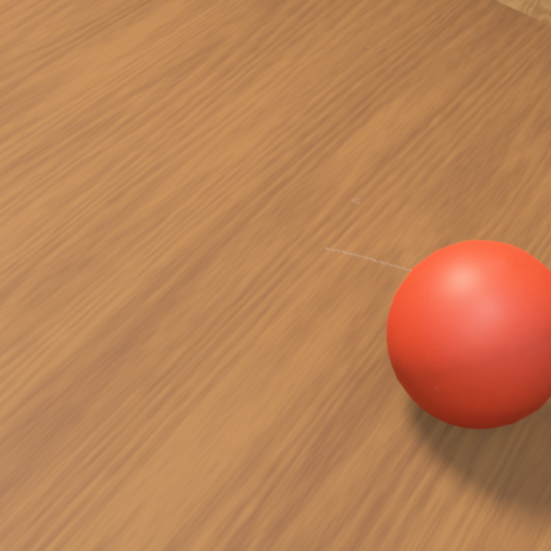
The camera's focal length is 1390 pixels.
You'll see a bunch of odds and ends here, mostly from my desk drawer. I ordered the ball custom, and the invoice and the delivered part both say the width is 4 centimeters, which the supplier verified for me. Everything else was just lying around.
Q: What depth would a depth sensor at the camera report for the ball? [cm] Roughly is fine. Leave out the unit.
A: 28
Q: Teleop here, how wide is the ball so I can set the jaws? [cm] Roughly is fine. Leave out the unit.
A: 4
